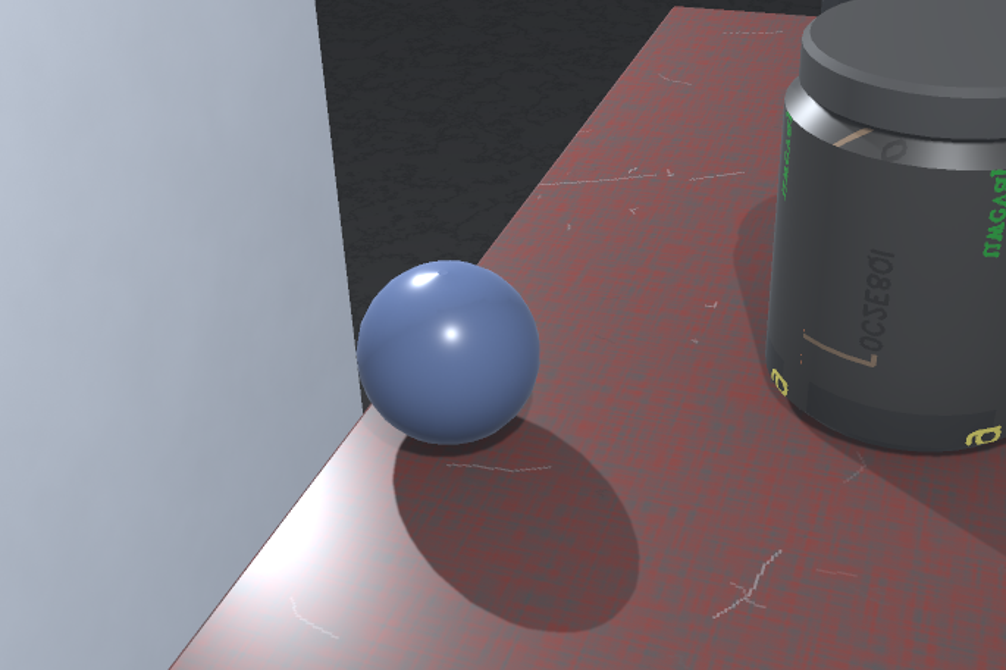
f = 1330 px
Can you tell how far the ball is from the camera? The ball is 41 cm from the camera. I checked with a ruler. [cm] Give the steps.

Depth ≈ 41.0 cm, as given
Answer: 41.0 cm
